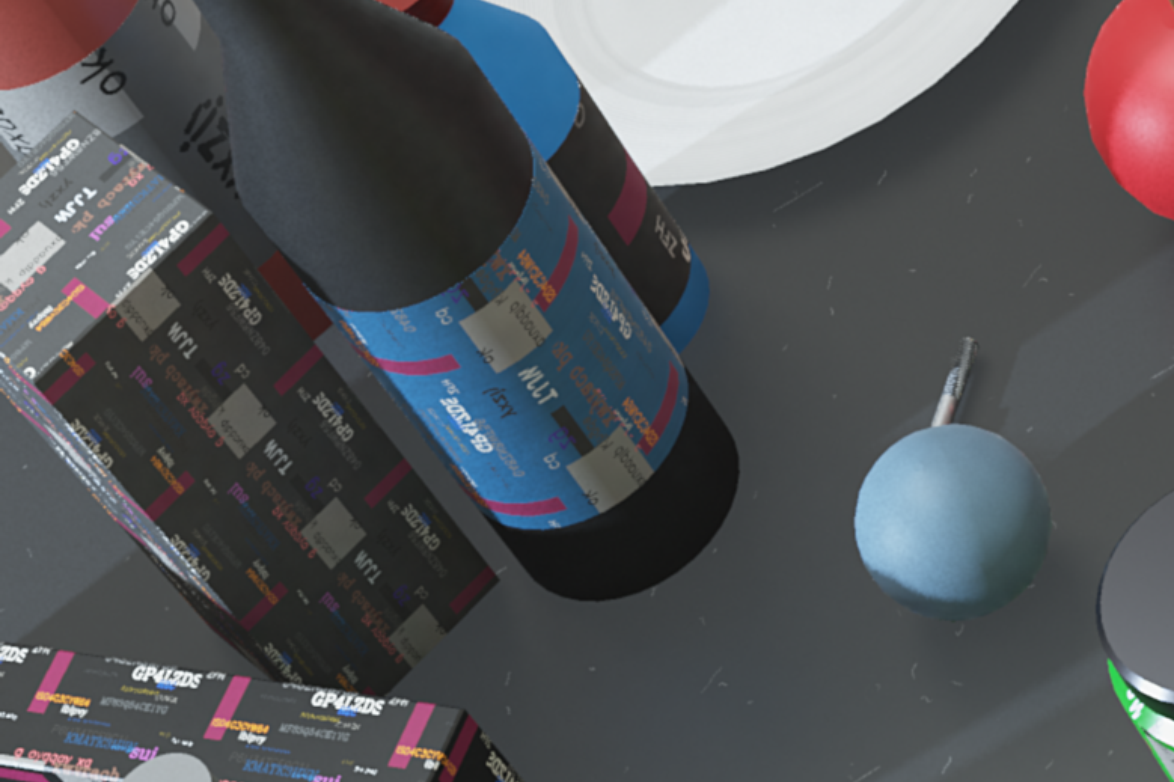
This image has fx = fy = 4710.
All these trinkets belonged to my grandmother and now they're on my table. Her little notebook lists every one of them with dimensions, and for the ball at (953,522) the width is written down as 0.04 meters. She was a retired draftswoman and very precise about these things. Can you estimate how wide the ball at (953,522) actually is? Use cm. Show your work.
True size = 4.0 cm (your figure)
Answer: 4.0 cm
